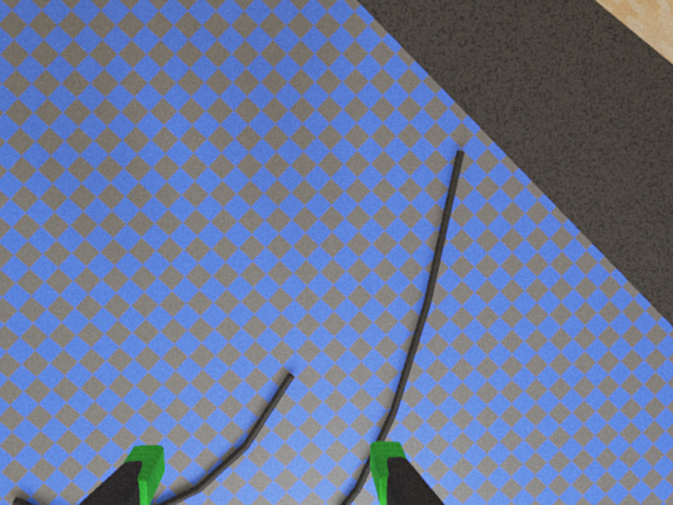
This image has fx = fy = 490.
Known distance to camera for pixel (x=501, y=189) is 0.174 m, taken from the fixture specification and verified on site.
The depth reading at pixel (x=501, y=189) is 0.174 m.
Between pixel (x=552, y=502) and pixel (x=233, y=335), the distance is 0.133 m.
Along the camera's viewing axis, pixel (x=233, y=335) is 0.164 m out.
